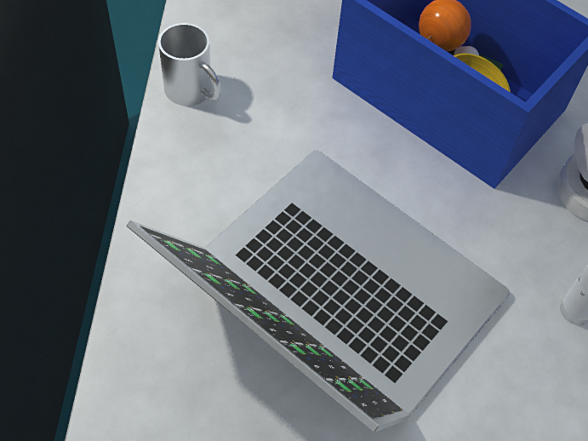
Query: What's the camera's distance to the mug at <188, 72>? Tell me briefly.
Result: The depth at the mug at <188, 72> is 1.181 m.
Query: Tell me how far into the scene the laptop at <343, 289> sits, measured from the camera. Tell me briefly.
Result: The laptop at <343, 289> sits 1.077 m from the camera.
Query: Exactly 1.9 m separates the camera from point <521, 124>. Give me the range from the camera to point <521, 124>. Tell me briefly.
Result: The depth of point <521, 124> is 1.9 m.
